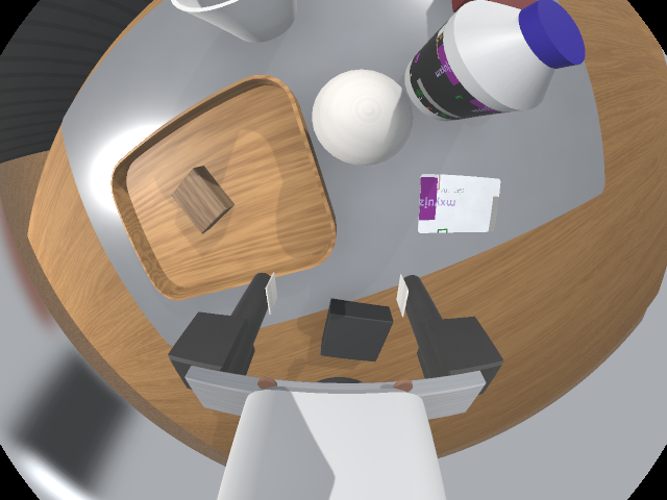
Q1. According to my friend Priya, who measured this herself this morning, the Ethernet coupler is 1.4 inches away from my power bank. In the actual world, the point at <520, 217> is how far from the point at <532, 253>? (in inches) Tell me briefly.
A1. The distance from the point at <520, 217> to the point at <532, 253> is 2.2 inches.

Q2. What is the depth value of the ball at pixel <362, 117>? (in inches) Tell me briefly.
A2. In camera coordinates, the ball at pixel <362, 117> has a depth of 4.5 inches.

